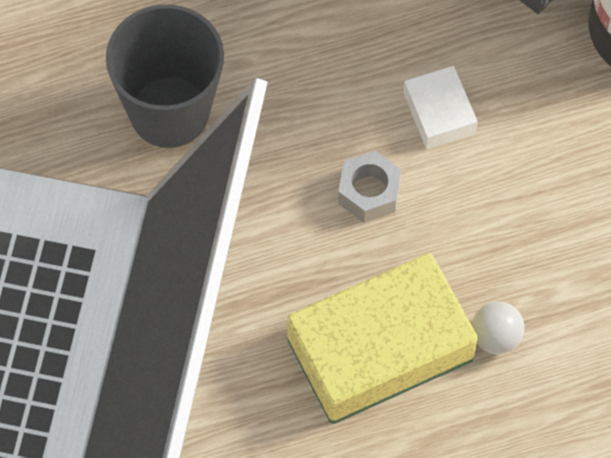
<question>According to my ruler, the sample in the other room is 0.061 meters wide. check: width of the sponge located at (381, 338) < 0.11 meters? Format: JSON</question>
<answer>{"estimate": true}</answer>
